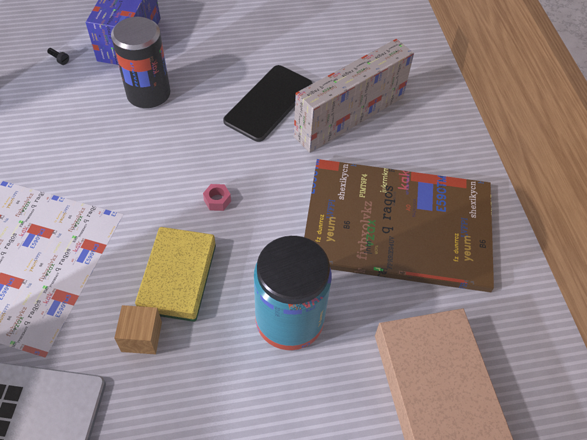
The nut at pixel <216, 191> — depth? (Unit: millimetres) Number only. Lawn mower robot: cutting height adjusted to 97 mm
869
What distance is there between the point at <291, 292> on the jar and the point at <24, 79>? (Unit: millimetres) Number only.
604
